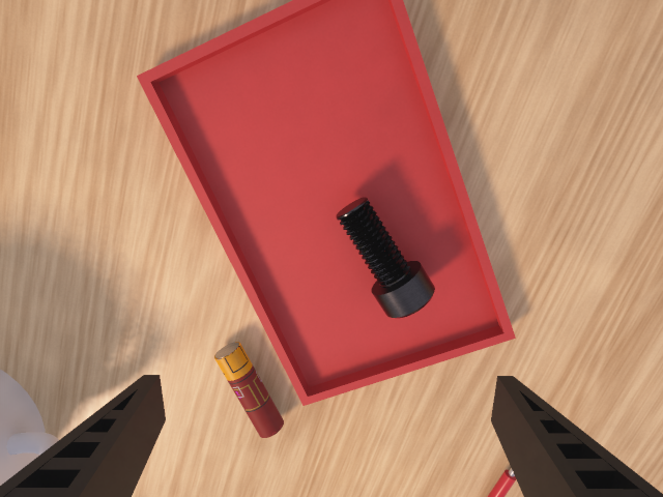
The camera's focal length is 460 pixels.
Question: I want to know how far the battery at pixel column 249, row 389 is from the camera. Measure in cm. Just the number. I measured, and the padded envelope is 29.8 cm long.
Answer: 22.7

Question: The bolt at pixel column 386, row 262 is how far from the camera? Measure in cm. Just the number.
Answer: 19.3

